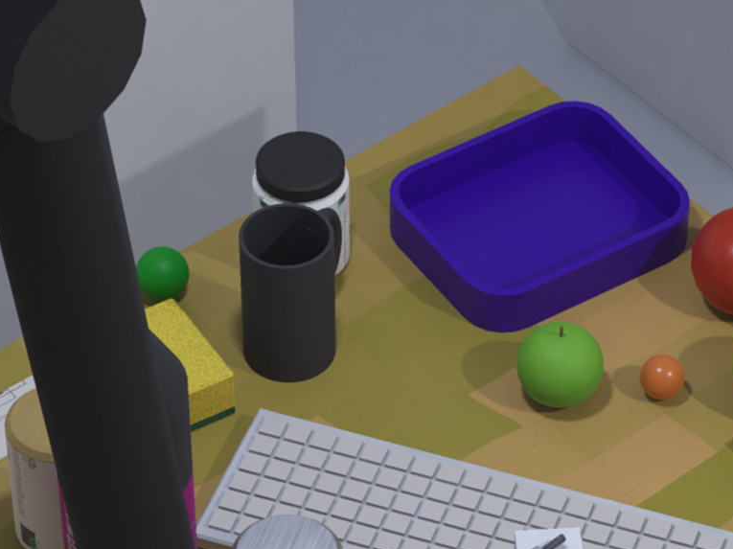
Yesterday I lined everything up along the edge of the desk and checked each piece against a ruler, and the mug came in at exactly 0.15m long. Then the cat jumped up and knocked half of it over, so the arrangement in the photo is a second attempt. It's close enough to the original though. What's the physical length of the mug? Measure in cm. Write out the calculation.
Physical size = 15.0 cm (from the question)
Answer: 15.0 cm
